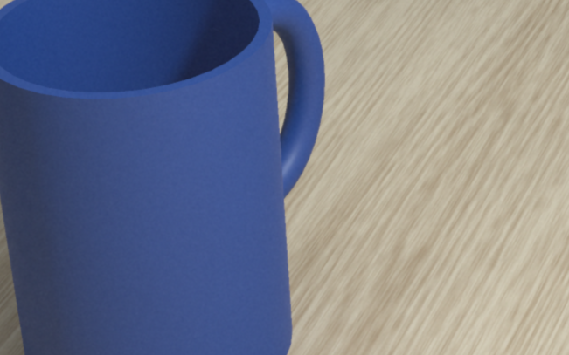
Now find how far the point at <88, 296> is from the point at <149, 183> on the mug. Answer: 3.6 cm.
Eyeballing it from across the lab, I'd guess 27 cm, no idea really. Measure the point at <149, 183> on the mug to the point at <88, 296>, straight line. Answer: 3.6 cm.
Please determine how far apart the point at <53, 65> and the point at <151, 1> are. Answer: 3 cm.
